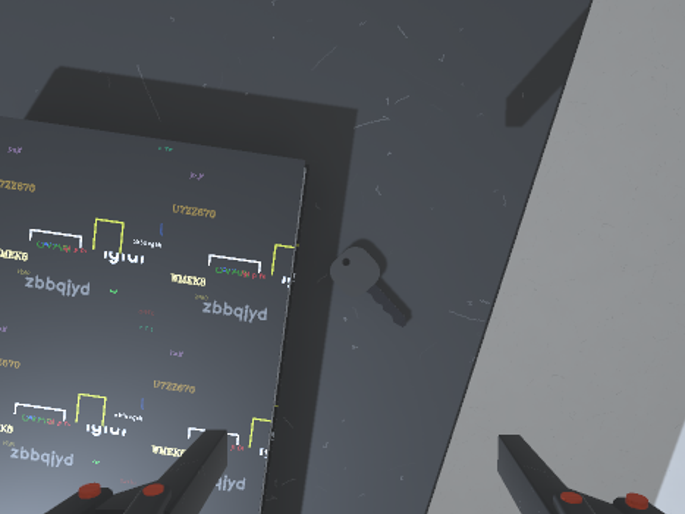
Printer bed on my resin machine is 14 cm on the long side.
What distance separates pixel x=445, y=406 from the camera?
Approximately 25.5 cm
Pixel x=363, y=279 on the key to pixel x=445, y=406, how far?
Approximately 7.8 cm
